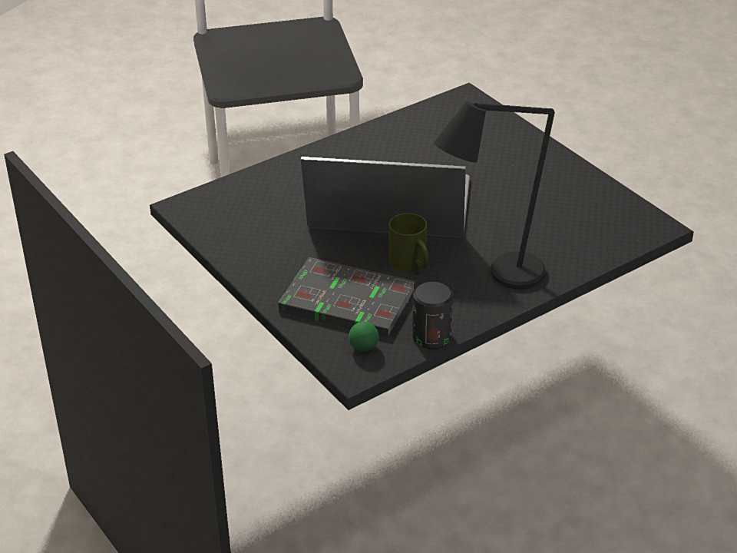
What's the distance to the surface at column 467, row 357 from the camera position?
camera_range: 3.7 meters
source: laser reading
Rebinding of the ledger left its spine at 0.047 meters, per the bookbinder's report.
3.7 meters.

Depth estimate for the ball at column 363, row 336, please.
2.62 meters.

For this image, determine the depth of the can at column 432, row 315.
2.6 meters.

